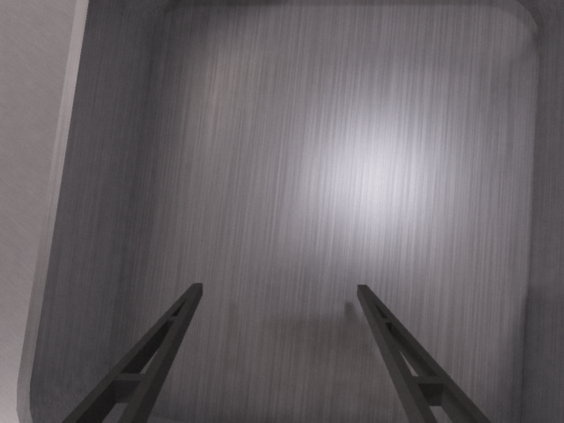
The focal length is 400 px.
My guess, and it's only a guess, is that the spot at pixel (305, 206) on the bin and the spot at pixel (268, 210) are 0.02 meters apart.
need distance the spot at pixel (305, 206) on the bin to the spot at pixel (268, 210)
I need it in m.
0.022 m
